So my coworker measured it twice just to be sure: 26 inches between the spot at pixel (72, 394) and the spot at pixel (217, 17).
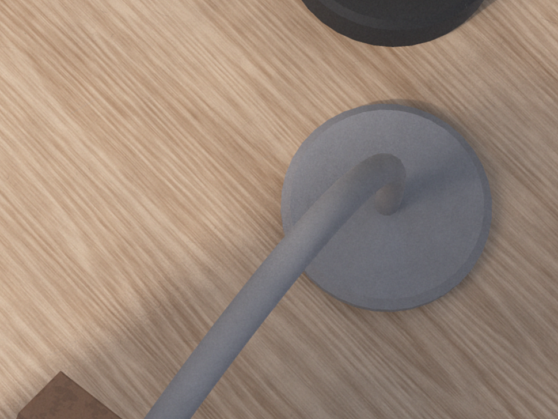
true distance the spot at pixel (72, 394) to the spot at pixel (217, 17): 26 inches.
